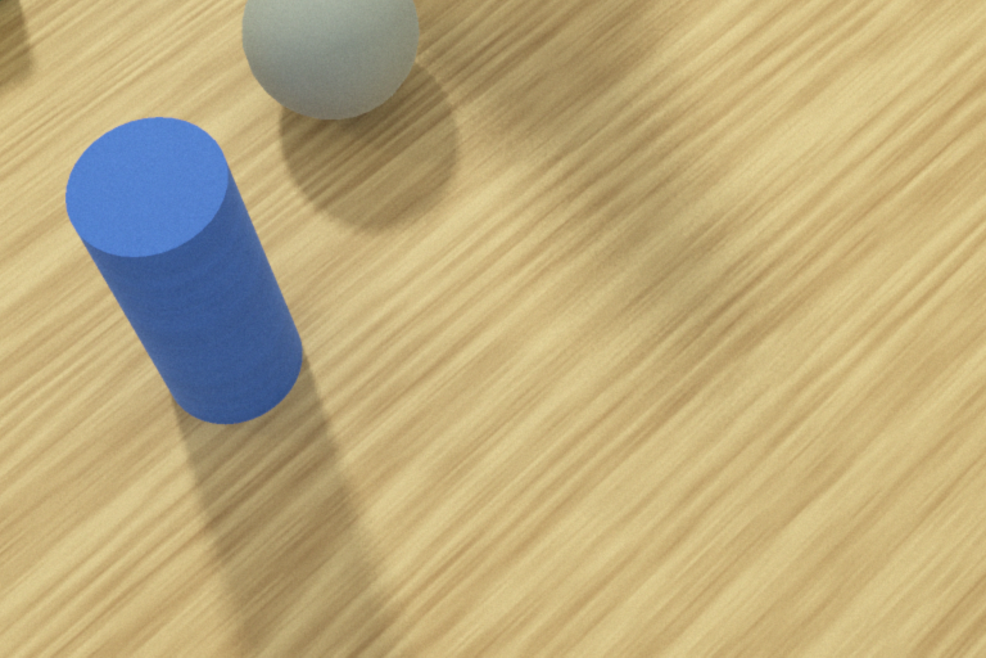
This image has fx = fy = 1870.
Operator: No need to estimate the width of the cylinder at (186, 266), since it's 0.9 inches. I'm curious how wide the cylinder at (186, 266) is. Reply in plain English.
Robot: Based on your figure, 0.9 inches.
